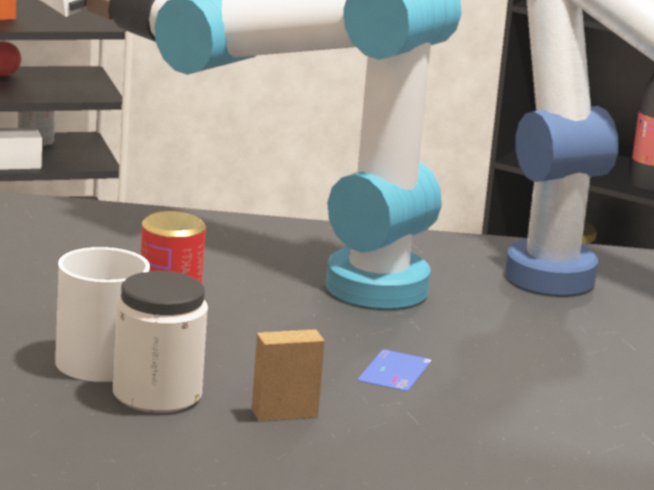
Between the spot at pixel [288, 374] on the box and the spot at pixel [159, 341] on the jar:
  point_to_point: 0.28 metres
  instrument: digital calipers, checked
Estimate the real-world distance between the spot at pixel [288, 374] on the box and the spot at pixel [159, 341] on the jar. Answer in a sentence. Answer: It comes to 0.28 metres.
